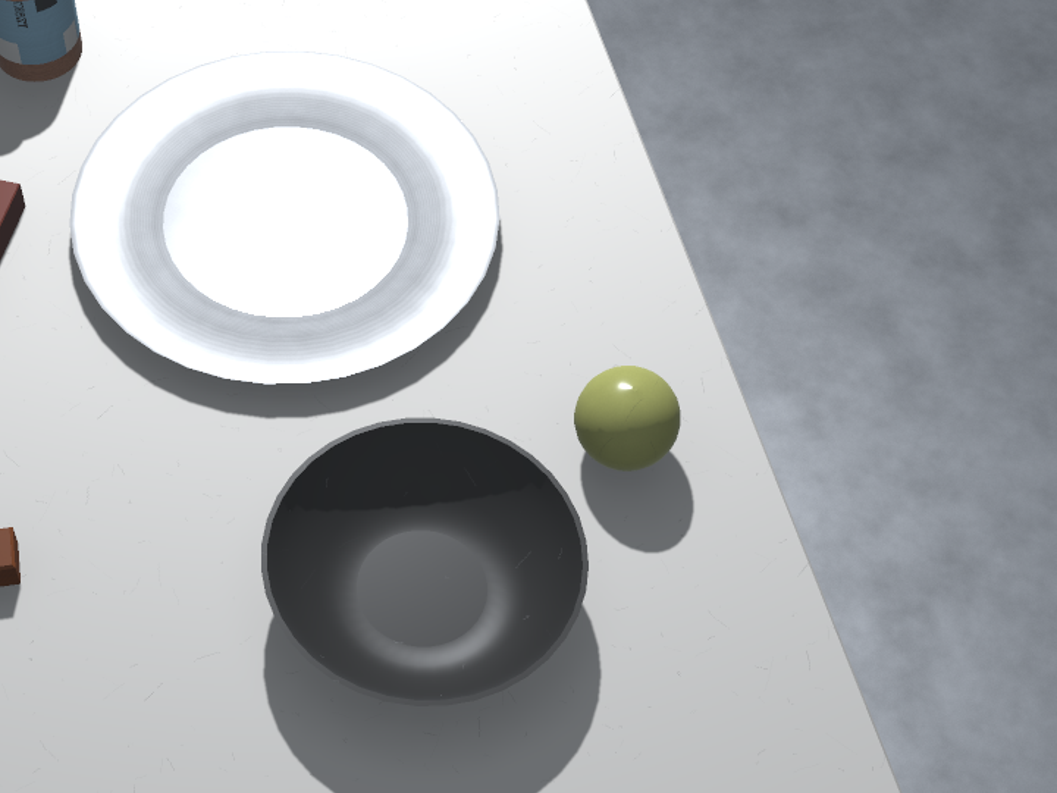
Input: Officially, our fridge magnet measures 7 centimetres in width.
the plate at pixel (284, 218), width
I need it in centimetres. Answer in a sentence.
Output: The width across the plate at pixel (284, 218) works out to 25.2 centimeters.
